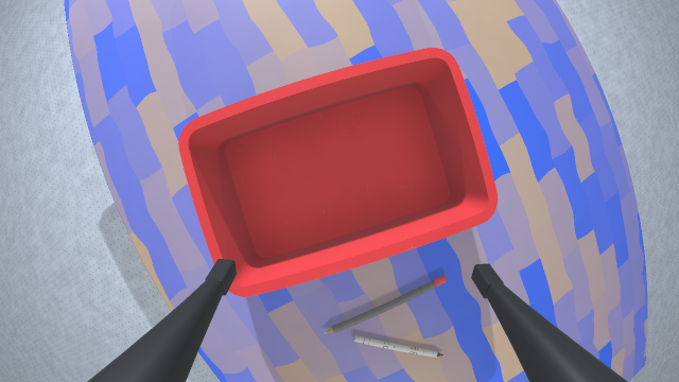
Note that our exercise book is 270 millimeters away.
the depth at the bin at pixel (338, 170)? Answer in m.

about 0.277 meters

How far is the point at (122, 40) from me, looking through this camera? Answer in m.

about 0.266 meters

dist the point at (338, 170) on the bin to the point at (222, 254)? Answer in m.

about 0.127 meters

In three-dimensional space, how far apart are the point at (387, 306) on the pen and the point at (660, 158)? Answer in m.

about 2.064 meters

